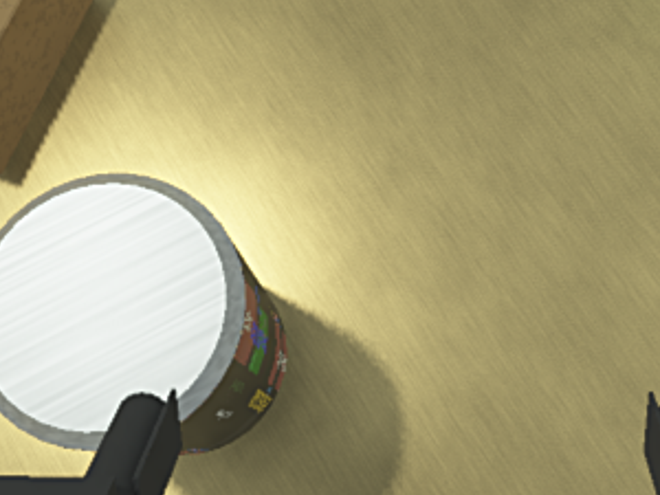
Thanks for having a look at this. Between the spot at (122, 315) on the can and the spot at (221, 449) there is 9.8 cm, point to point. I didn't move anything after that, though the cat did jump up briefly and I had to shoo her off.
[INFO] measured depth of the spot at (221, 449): 27.5 cm
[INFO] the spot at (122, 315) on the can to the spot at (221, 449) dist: 9.8 cm
